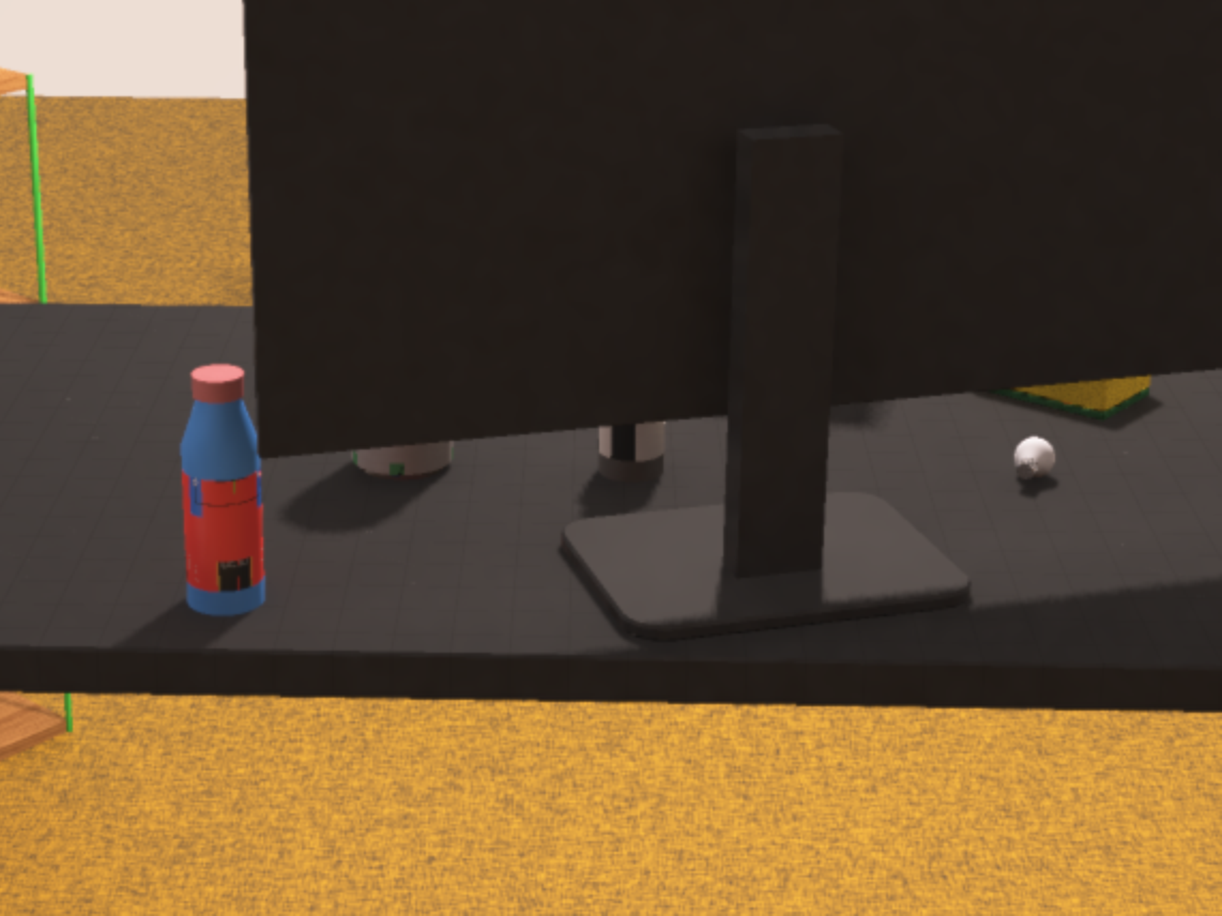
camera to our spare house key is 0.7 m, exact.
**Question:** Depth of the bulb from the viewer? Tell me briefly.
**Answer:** Roughly 1.71 m.

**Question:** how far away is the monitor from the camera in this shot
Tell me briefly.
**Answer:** Its depth is about 1.48 m.

